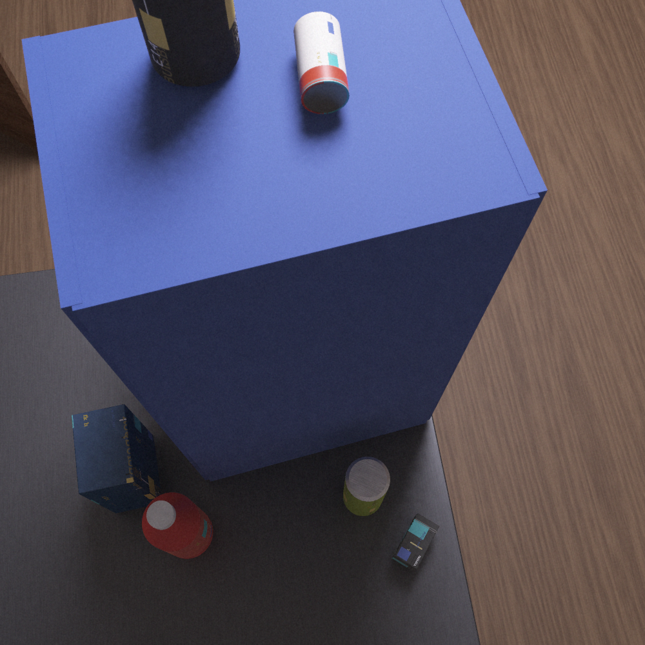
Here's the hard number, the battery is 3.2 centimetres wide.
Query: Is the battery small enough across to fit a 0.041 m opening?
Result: Yes.
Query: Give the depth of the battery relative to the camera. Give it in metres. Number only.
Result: 0.481
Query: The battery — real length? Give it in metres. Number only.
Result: 0.069
